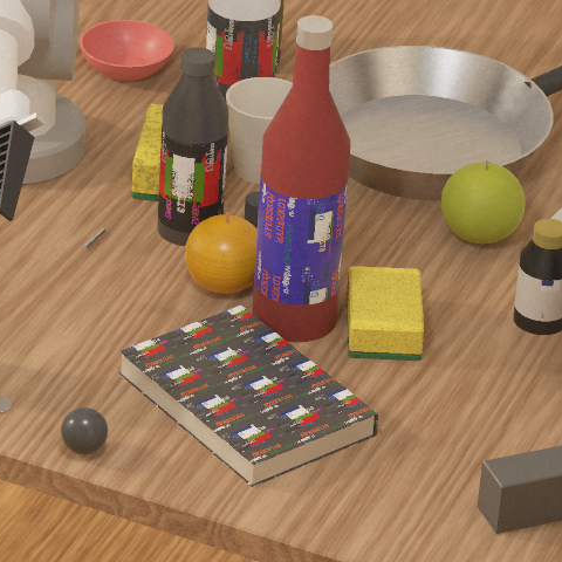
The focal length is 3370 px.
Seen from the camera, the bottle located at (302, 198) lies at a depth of 2.9 m.
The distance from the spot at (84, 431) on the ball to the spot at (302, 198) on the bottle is 0.28 m.
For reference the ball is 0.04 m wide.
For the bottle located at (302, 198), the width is 0.08 m.
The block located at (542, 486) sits 2.89 m from the camera.
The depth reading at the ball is 2.95 m.
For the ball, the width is 0.04 m.
